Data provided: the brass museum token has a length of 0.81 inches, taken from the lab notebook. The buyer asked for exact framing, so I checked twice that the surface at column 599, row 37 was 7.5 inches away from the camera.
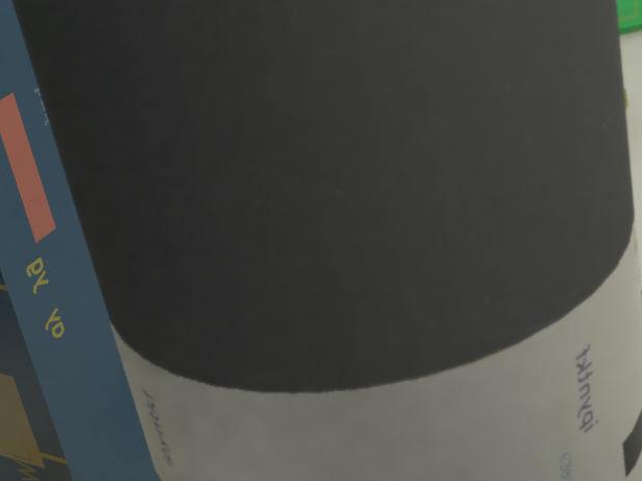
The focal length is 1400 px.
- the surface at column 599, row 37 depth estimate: 7.5 inches
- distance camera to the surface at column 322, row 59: 6.6 inches
